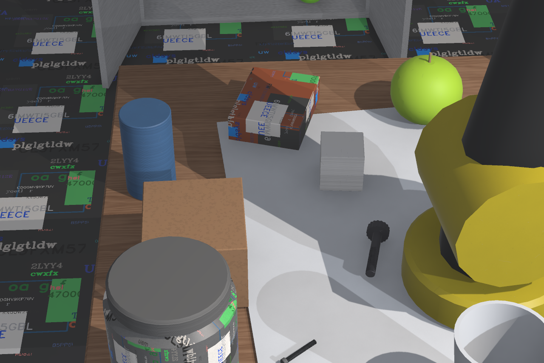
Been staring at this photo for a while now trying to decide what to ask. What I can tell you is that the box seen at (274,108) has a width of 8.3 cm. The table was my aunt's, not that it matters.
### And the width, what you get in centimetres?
According to the information above, 8.3 cm.

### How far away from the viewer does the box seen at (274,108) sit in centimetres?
It's 108.8 cm away.

